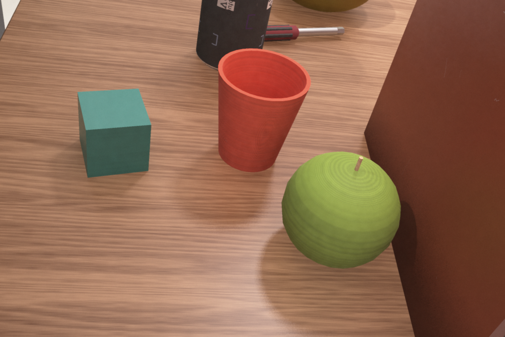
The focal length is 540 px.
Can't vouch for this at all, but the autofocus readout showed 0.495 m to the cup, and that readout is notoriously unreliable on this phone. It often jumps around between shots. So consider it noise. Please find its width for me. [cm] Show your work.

Distance ≈ 39.8 cm
Endpoints: (218, 110), (298, 110)
Apparent size = 298 − 218 = 80 px
True size = distance × apparent size / focal length = 39.8 × 80 / 540 = 5.9 cm
